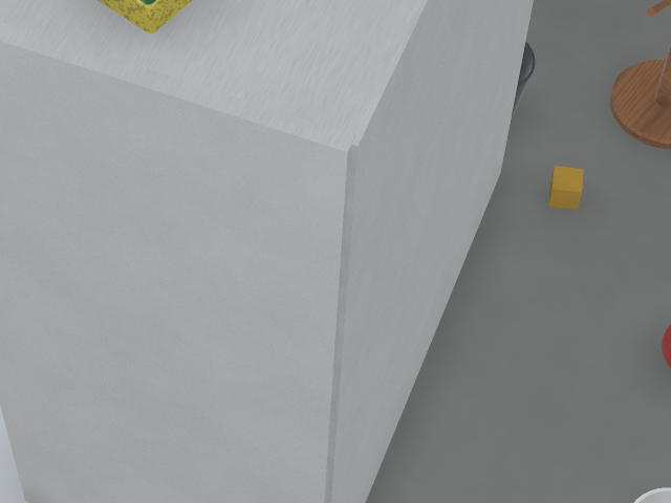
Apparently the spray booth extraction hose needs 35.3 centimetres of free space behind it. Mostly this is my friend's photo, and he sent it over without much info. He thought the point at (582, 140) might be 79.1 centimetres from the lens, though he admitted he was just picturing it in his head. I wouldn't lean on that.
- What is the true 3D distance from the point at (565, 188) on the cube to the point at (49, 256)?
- Roughly 68.5 centimetres in a straight line.
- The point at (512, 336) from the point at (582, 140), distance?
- It's about 25.6 centimetres.
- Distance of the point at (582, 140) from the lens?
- Roughly 173.1 centimetres.
